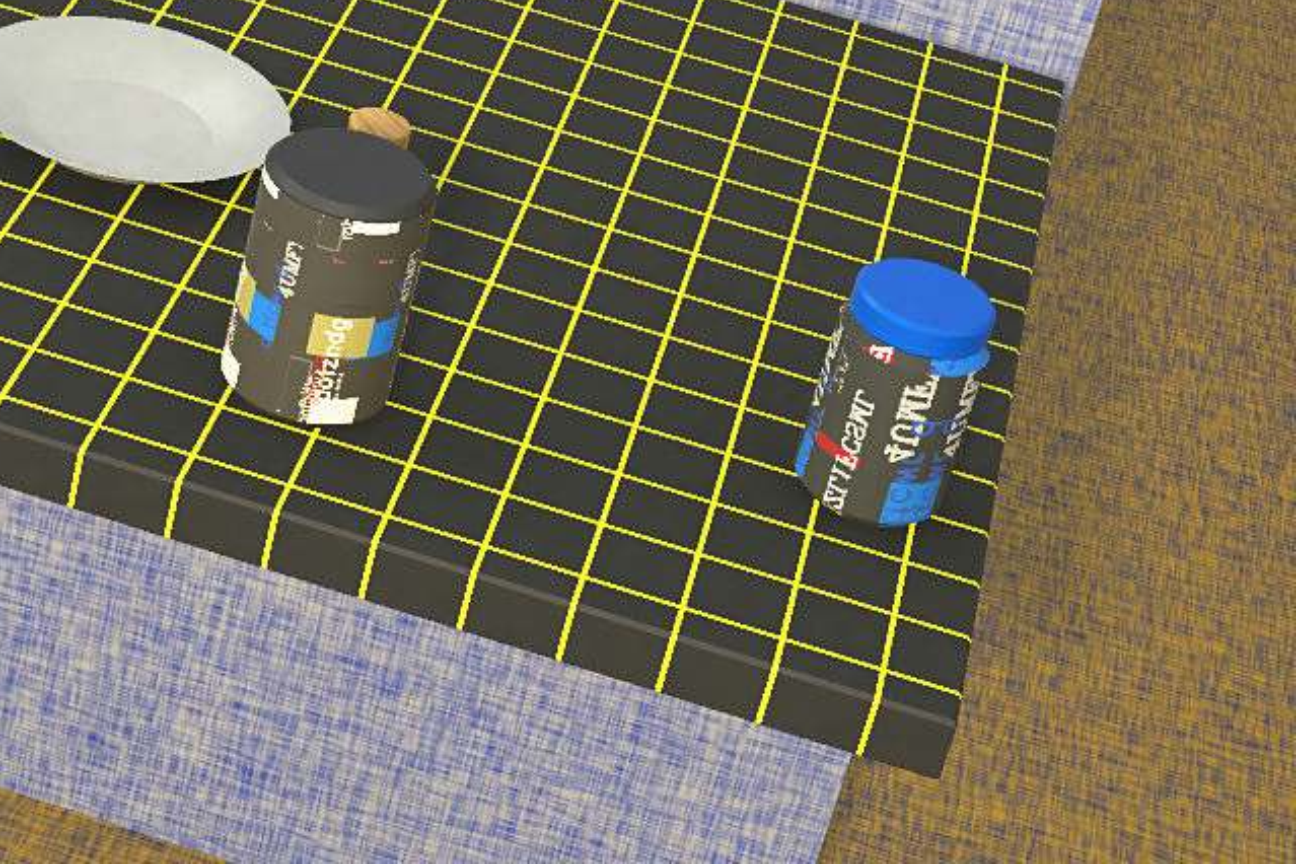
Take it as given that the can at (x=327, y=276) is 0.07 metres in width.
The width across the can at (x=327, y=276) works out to 0.07 metres.
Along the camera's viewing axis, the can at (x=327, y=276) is 1.49 metres out.
